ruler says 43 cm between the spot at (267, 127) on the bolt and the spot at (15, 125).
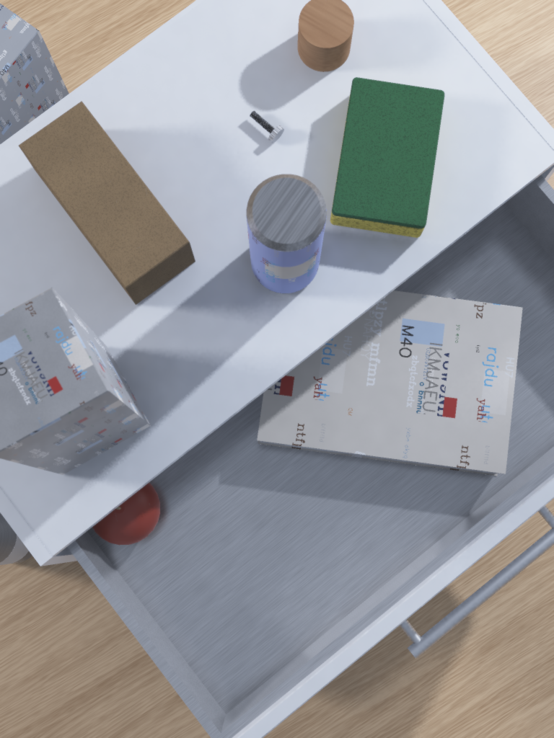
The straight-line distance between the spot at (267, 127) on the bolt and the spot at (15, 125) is 43 cm.
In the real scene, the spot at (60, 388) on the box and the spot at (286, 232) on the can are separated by 25 cm, point to point.
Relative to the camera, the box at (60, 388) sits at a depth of 82.4 cm.
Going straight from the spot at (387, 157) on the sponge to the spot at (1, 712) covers 97.8 cm.
